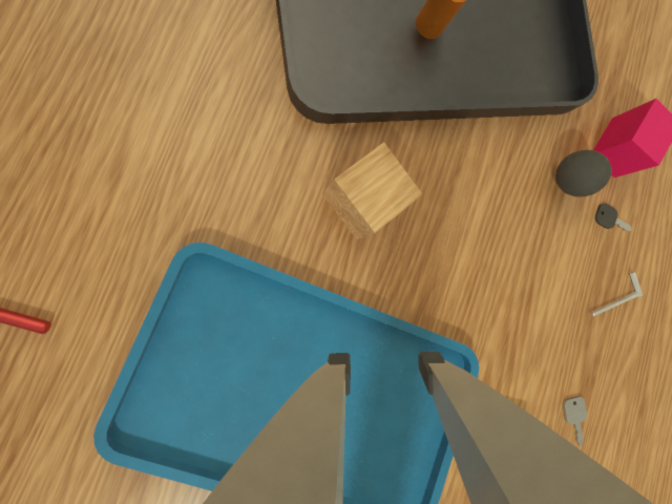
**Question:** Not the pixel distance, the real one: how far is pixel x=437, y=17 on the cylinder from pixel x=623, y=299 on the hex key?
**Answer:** about 0.319 meters

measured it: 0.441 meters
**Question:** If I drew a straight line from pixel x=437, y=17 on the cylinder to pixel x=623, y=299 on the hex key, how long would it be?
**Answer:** 0.441 meters

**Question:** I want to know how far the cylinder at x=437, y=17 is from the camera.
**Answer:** about 0.422 meters

